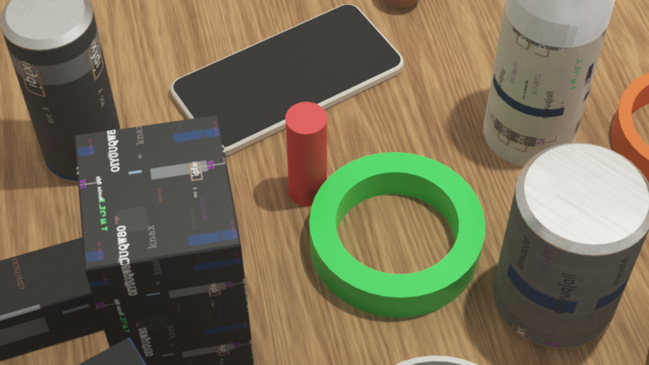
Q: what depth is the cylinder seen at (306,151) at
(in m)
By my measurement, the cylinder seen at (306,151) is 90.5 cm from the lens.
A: 0.905
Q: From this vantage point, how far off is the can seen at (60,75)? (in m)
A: 0.867
